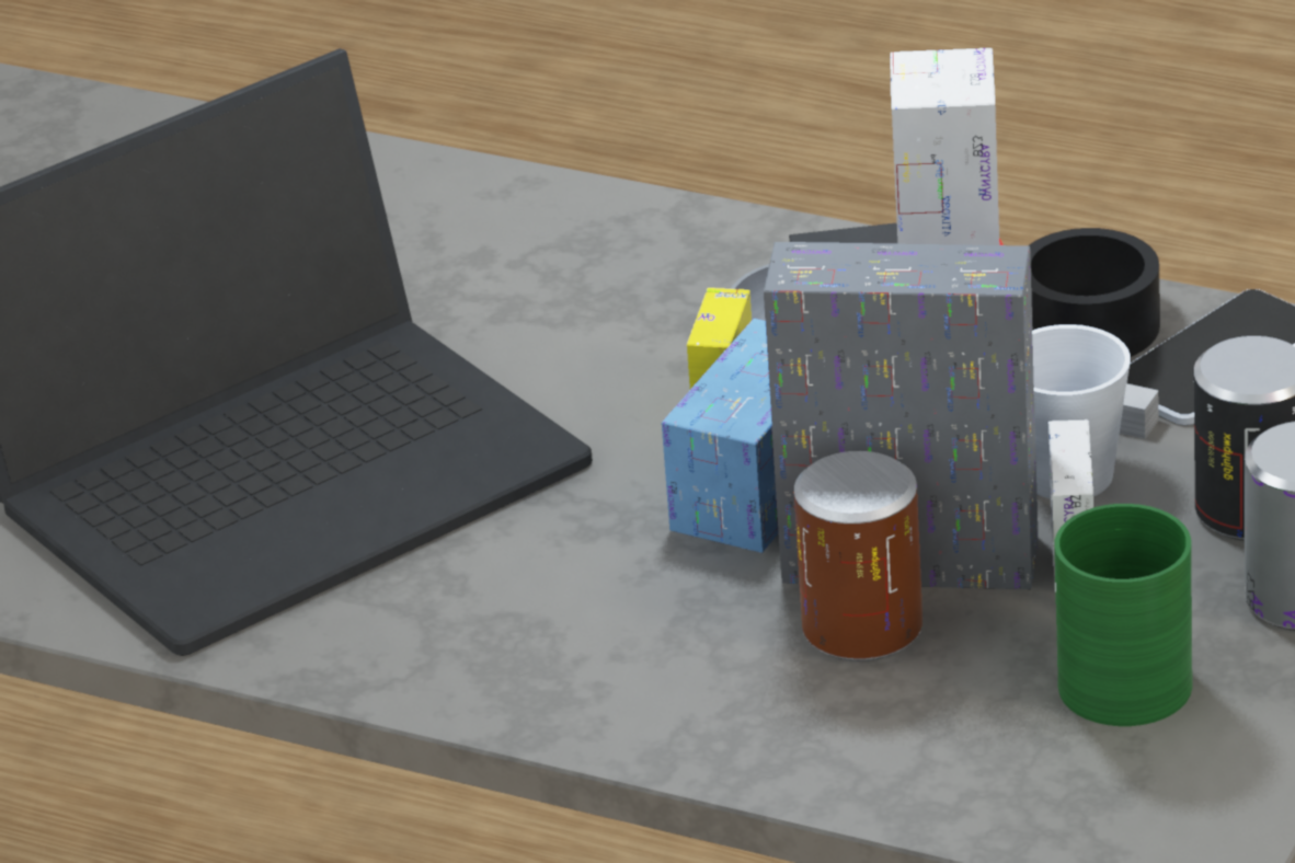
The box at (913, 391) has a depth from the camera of 10 feet.
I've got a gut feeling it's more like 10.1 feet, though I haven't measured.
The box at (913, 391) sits 10 feet from the camera.
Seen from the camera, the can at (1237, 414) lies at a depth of 10.1 feet.
